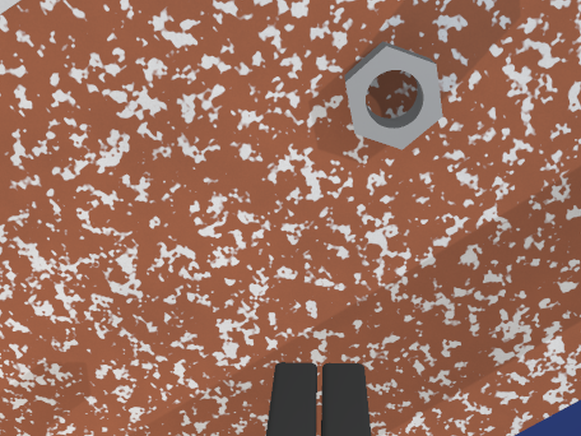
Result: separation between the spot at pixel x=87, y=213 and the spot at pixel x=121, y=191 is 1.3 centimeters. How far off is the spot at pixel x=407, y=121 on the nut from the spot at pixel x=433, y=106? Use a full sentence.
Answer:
The vector from the spot at pixel x=407, y=121 on the nut to the spot at pixel x=433, y=106 has a length of 0.8 centimeters.
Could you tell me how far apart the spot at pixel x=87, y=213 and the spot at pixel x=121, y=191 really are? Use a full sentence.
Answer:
As the crow flies, the spot at pixel x=87, y=213 to the spot at pixel x=121, y=191 is 1.3 centimeters.
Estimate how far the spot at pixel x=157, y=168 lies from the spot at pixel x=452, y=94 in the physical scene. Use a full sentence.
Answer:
A straight line from the spot at pixel x=452, y=94 to the spot at pixel x=157, y=168 would be 8.6 centimeters long.
